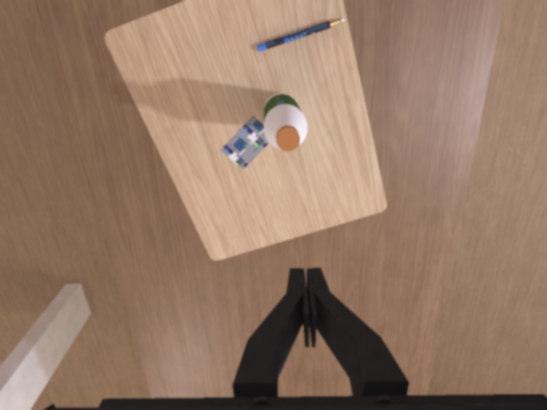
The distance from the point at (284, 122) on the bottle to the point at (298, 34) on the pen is 0.19 m.
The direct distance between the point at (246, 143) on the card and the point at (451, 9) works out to 0.39 m.
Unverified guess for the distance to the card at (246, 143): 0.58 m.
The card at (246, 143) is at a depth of 0.63 m.
